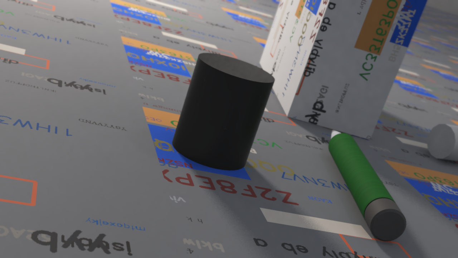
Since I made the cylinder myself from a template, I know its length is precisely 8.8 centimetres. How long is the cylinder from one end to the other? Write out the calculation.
Actual size: about 8.8 cm (as stated)
No estimate is needed, so the answer is 8.8 cm.
